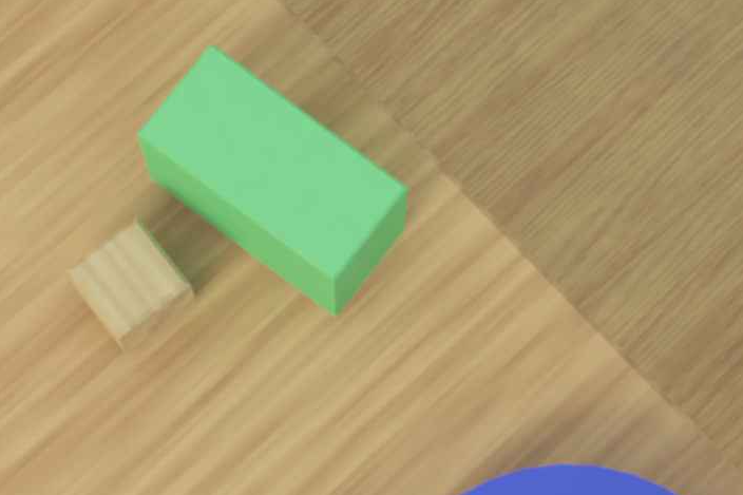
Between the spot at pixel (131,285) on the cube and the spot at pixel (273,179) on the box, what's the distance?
0.049 m

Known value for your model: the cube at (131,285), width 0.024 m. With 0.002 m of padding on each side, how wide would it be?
0.028 m

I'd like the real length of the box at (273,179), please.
0.073 m

